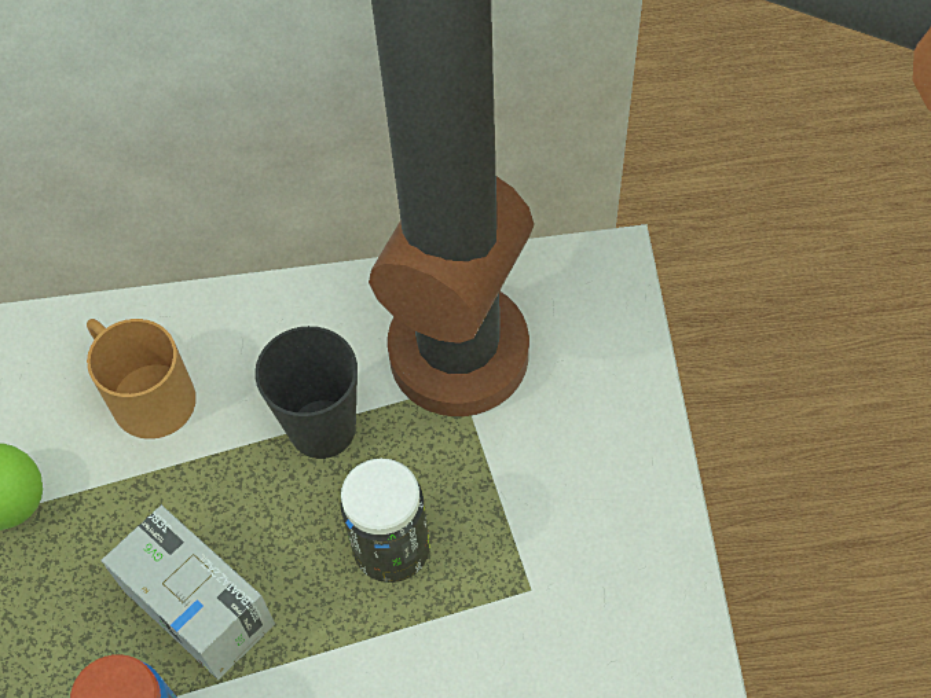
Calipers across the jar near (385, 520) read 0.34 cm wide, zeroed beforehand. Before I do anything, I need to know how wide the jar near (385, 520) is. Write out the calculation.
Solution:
0.34 cm can't be right, so I'll go by the picture.
Distance ≈ 115.6 cm
Edge pixels: (347, 530), (424, 510)
Size in pixels = √((424 − 347)² + (530 − 510)²) = 80 px
Focal length ≈ 1390 px
Actual size = distance × size in pixels ÷ focal length = 115.6 × 80 ÷ 1390 = 6.7 cm
